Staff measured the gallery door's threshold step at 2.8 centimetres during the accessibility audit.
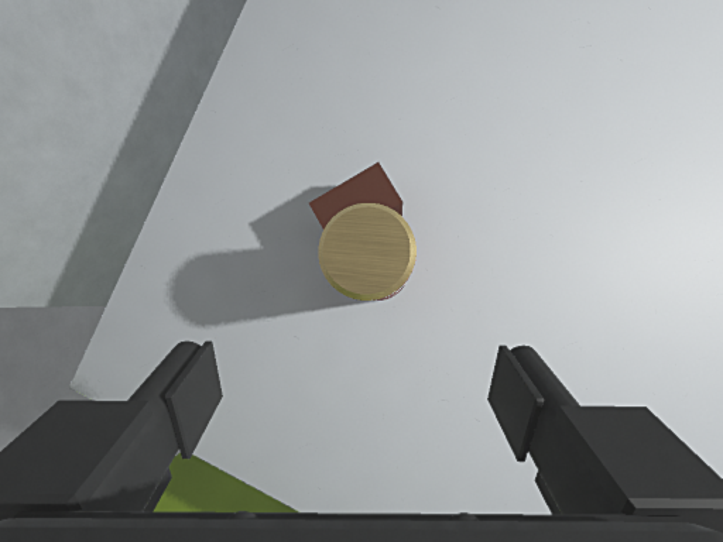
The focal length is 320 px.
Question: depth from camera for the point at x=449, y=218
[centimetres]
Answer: 33

